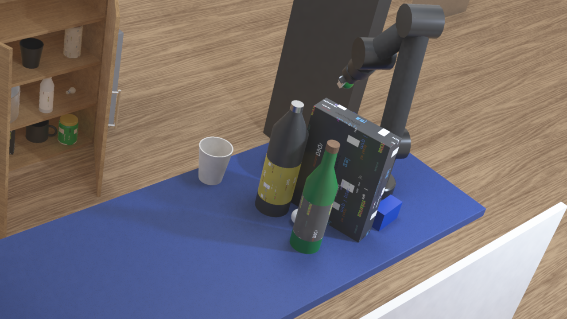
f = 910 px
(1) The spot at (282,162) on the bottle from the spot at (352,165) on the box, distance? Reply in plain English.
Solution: Roughly 0.17 m.
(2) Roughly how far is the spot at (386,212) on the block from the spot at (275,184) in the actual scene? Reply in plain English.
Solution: About 0.3 m, straight-line.
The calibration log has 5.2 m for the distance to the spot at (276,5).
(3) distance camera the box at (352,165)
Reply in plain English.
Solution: 2.16 m.
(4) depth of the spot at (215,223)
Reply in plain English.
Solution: 2.2 m from the camera.
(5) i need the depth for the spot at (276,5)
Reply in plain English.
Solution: 5.2 m, as you mentioned.
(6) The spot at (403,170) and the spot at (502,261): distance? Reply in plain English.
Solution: I get 0.46 m.
